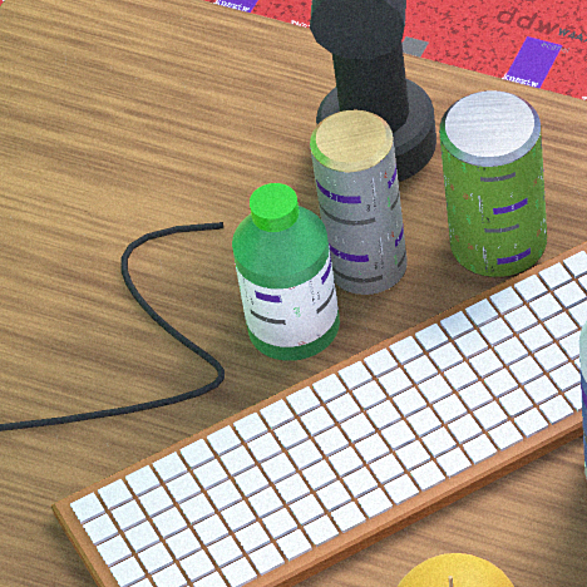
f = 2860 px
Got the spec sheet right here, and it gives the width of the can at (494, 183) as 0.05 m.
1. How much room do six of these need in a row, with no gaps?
0.3 m.
